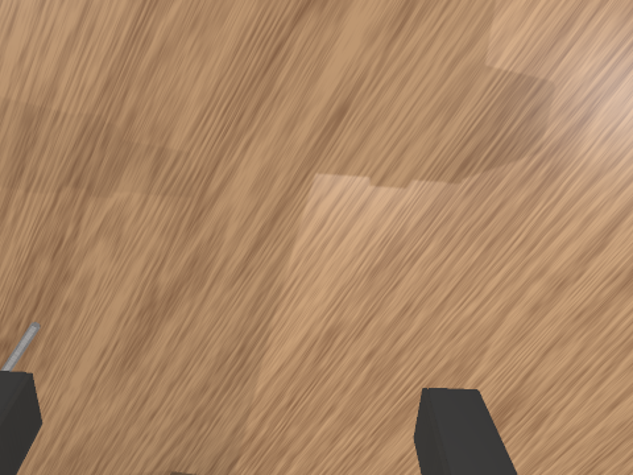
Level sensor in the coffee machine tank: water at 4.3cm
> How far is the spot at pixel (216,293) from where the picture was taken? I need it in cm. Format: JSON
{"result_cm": 21.4}
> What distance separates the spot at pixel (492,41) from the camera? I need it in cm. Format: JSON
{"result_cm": 17.6}
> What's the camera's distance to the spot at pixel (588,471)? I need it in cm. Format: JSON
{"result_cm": 24.3}
